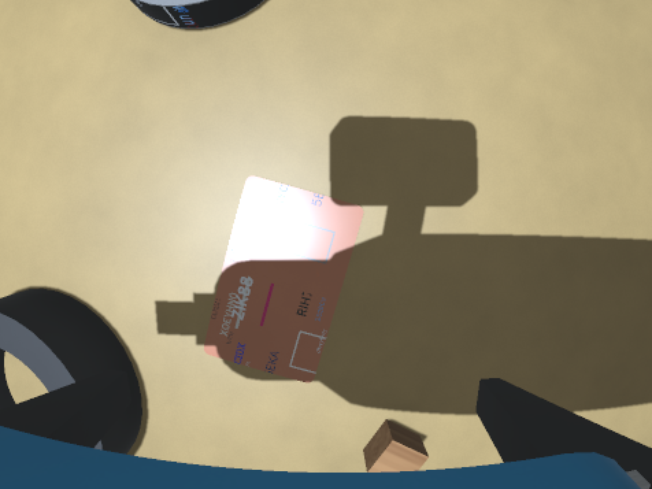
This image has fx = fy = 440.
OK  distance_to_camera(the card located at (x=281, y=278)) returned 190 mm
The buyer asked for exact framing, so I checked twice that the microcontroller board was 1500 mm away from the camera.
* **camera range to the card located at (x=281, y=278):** 190 mm
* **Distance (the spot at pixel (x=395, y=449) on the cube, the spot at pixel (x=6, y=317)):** 177 mm
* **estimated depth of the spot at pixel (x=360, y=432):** 199 mm
